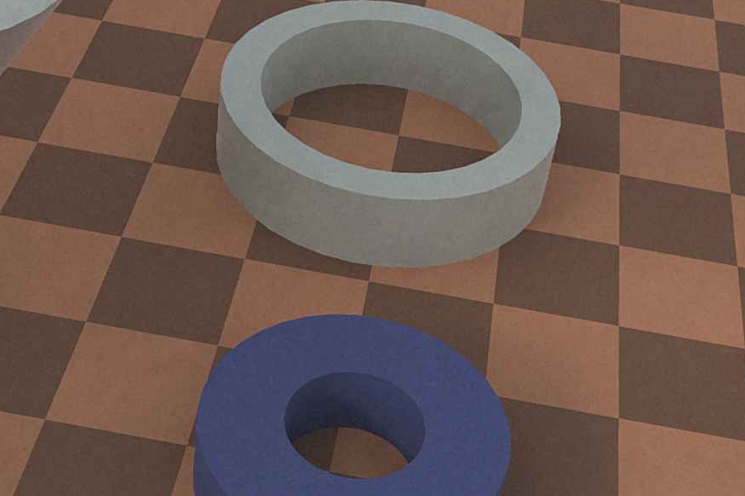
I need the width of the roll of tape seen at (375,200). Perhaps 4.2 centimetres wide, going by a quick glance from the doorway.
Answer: 9.4 centimetres
